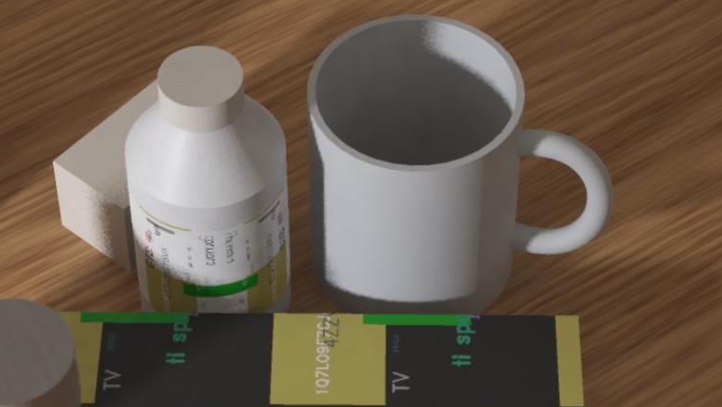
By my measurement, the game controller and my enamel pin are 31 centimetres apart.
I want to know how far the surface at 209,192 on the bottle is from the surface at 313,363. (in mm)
78 mm
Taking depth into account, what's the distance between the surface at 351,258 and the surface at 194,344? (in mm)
67 mm
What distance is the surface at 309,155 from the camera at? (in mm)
891 mm
